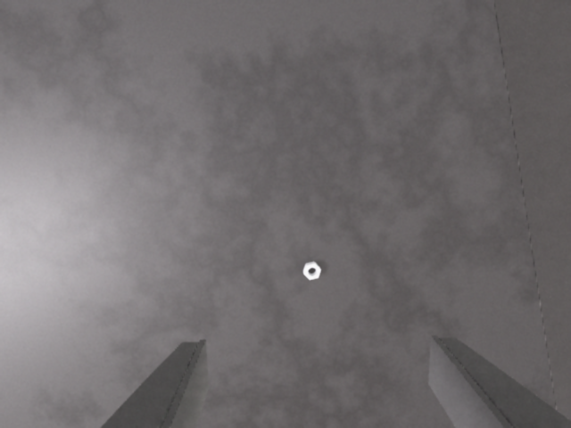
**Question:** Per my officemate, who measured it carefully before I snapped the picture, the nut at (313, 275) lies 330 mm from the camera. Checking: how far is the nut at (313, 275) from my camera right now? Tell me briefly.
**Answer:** According to the information above, 330 mm.

